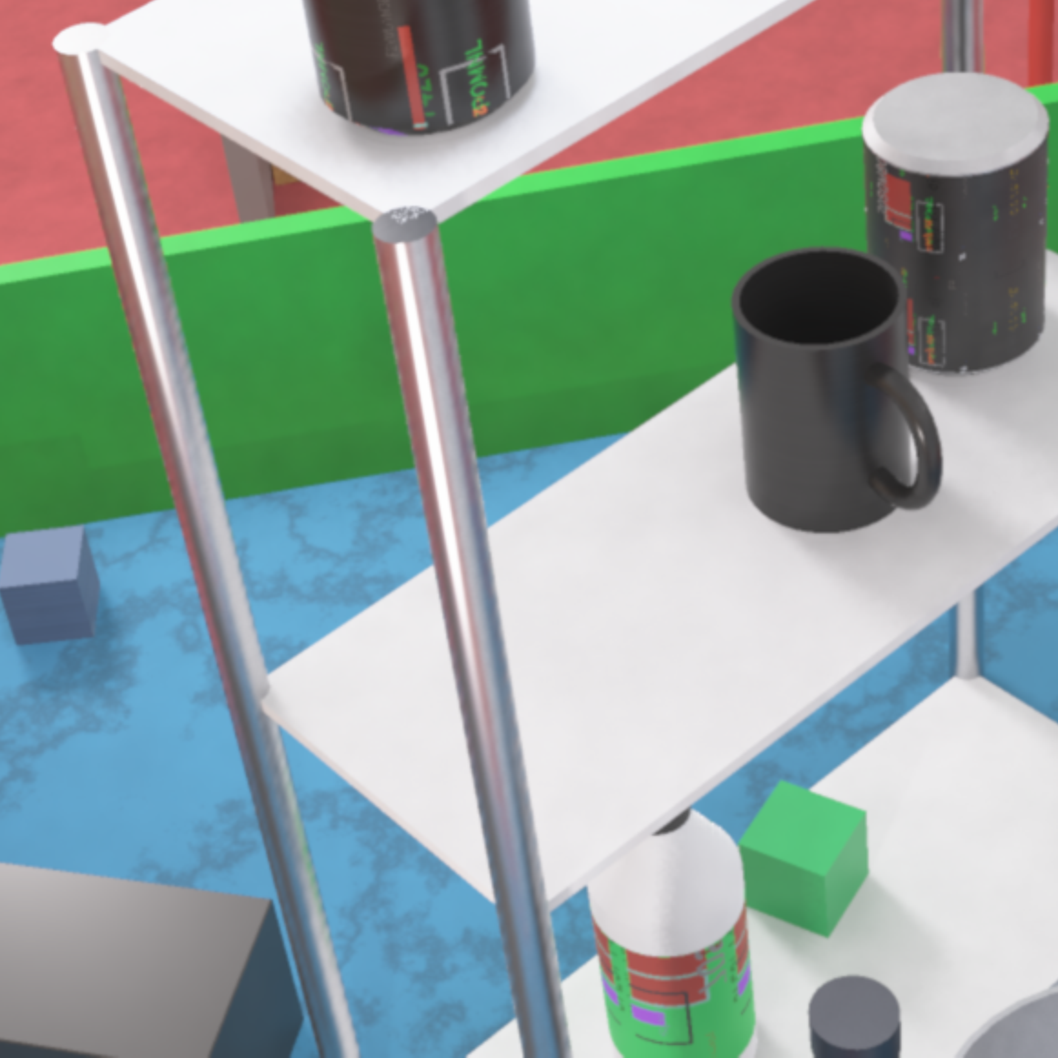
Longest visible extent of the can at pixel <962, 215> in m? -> 0.126
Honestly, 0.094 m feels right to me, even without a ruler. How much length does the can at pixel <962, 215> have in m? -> 0.126
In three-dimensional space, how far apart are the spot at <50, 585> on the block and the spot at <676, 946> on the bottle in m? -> 0.496
